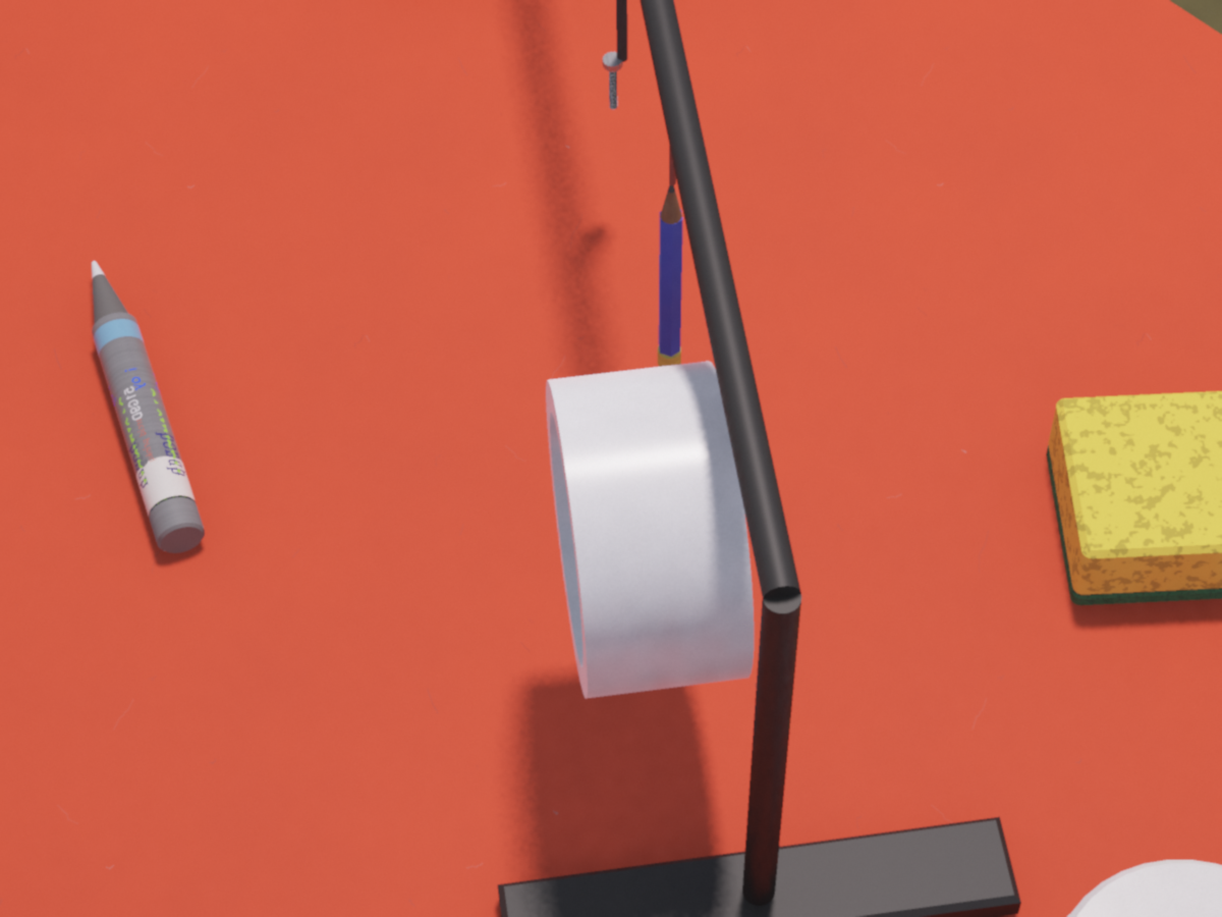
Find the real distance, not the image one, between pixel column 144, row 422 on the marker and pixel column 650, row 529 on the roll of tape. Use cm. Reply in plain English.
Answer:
Around 25.5 centimeters.
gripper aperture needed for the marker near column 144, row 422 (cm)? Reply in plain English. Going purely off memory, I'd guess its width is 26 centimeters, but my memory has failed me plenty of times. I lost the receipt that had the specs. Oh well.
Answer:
Looks like 1.6 centimeters.
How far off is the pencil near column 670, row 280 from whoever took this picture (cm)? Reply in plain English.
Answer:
Its depth is about 87.8 centimeters.
